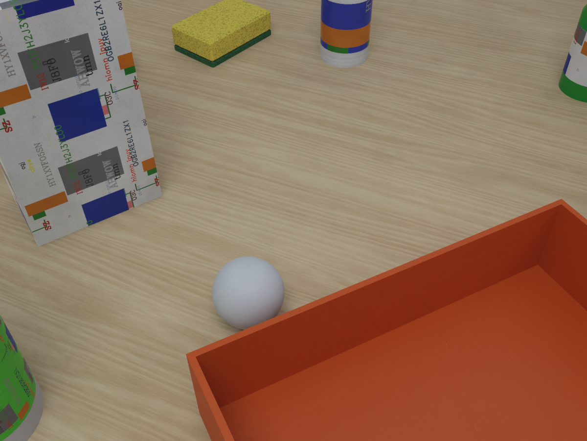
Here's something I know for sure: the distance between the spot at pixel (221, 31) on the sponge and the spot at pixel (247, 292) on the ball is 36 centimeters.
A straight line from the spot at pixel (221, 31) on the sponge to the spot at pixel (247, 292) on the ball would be 36 centimeters long.
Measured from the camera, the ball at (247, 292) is 38.3 centimeters away.
